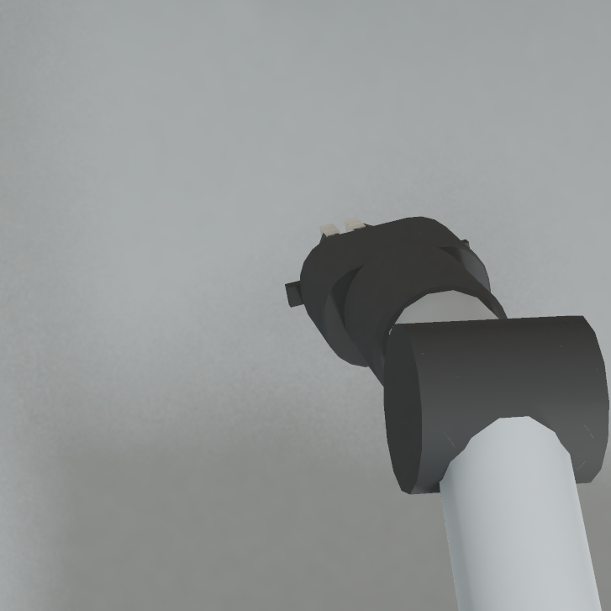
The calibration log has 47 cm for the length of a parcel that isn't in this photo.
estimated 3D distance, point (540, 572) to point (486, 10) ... 169 cm
